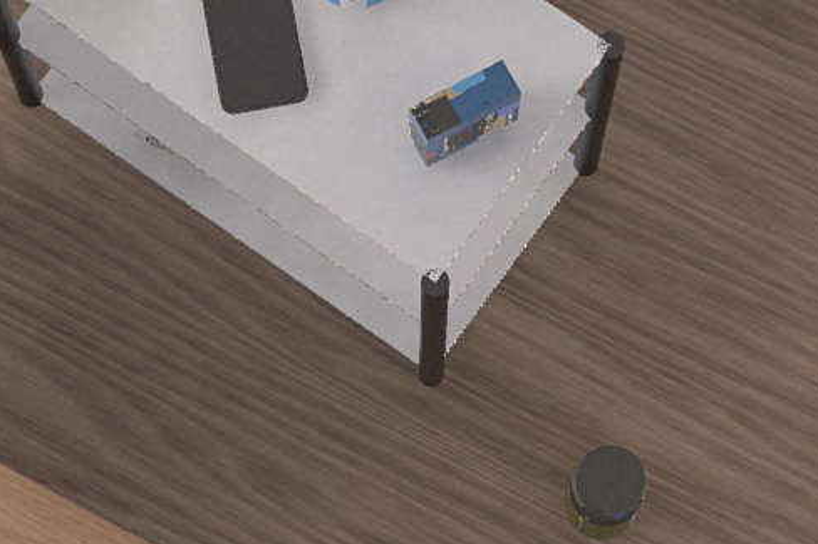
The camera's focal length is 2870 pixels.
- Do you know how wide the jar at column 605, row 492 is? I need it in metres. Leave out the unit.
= 0.06
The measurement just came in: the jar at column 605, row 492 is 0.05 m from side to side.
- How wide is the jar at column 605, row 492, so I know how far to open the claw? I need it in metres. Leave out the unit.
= 0.05
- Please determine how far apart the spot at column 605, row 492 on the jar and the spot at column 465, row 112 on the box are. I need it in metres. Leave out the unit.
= 0.32
